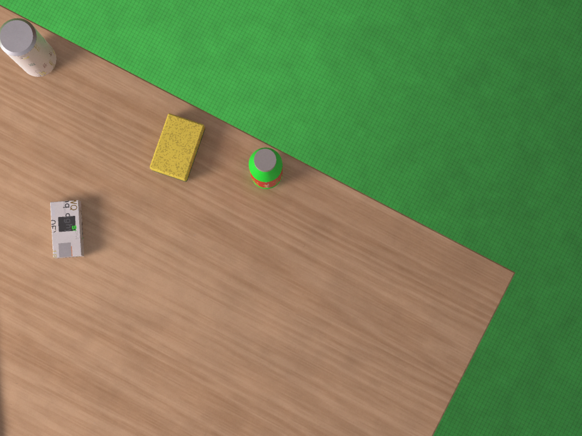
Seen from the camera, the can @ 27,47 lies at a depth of 141 centimeters.
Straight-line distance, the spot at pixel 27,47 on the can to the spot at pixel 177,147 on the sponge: 25 centimeters.
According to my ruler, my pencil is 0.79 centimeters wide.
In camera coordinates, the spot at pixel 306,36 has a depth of 231 centimeters.
